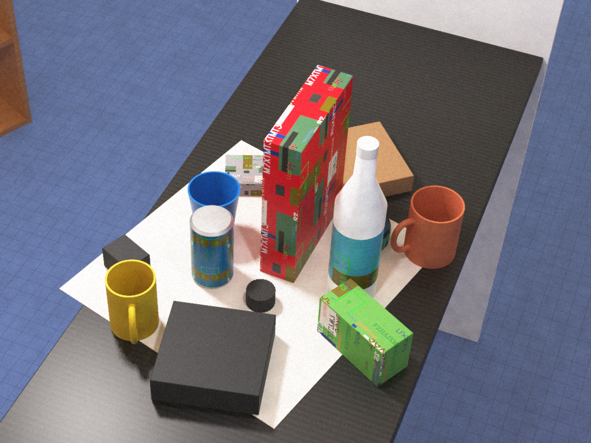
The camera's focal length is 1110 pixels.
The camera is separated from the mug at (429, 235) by 5.6 ft.
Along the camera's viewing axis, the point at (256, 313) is 5.3 ft out.
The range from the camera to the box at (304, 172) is 5.2 ft.
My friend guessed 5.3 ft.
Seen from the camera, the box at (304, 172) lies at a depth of 5.2 ft.
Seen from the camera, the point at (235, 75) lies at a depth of 11.6 ft.
